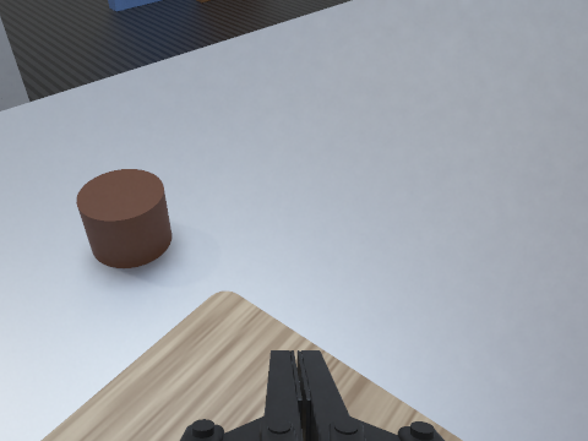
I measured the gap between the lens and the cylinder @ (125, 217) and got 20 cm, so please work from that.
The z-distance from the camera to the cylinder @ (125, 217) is 20 cm.
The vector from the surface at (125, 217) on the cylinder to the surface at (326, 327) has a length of 9.5 cm.
